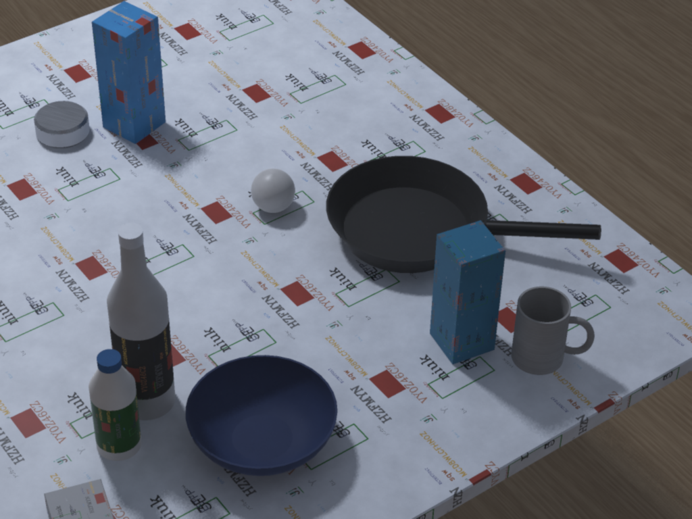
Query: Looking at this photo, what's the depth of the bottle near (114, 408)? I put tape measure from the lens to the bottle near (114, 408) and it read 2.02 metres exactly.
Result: 2.02 metres
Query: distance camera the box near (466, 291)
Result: ~2.13 metres
